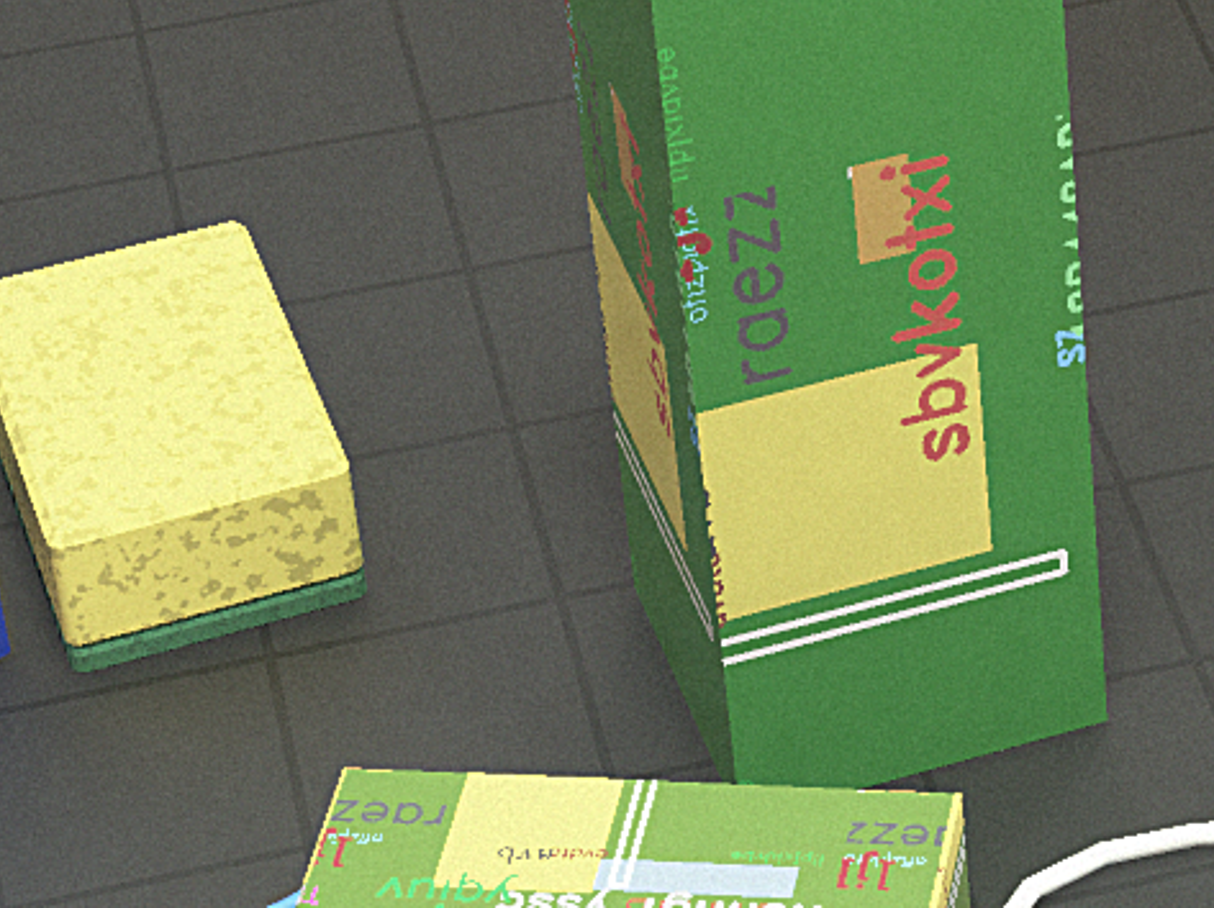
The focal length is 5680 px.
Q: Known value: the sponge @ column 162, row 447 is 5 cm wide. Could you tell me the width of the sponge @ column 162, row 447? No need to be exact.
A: 5 cm
